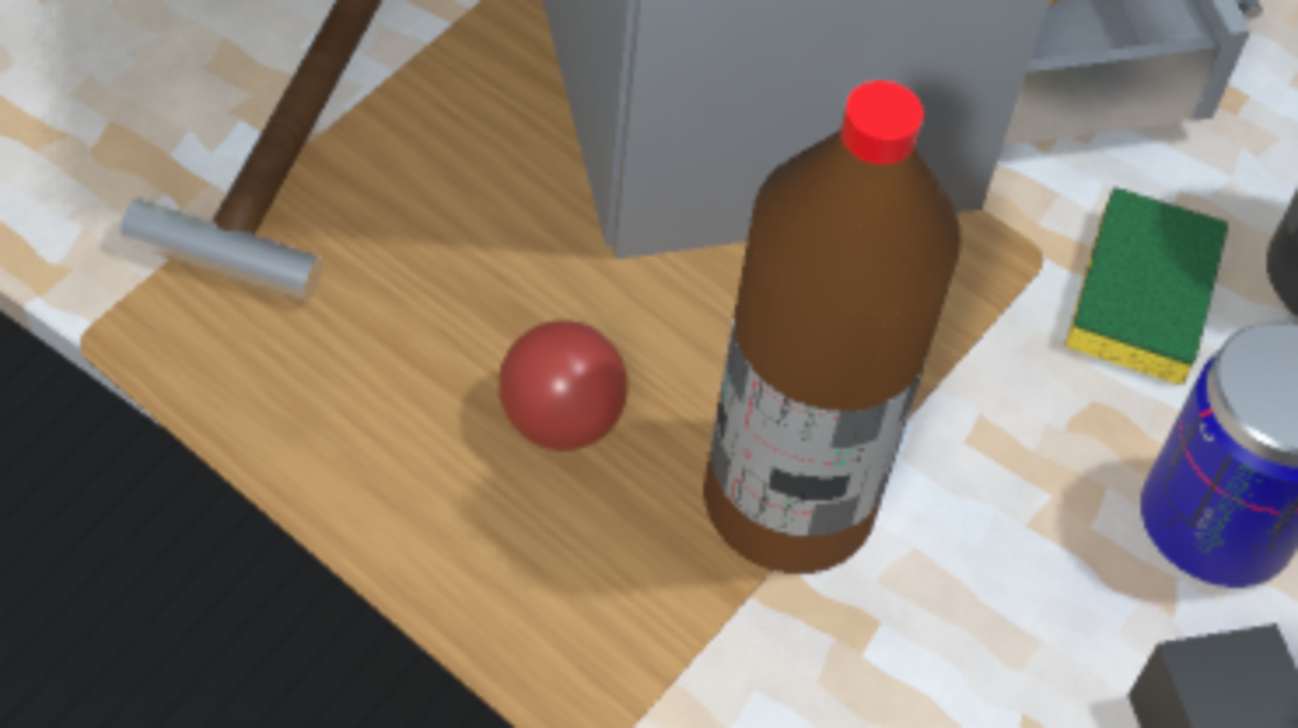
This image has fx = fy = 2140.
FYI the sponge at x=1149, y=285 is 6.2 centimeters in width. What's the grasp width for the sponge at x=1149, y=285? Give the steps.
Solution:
Physical size ≈ 6.2 cm (as stated)
No estimate is needed, so the answer is 6.2 cm.
